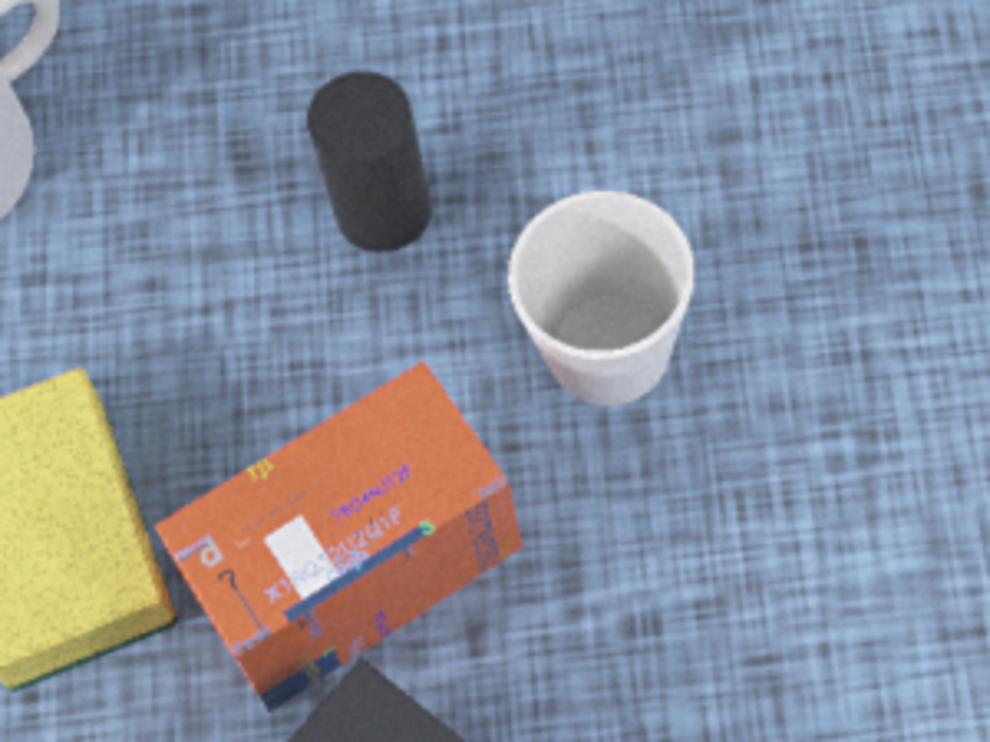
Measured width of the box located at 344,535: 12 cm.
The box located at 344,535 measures 12 cm across.
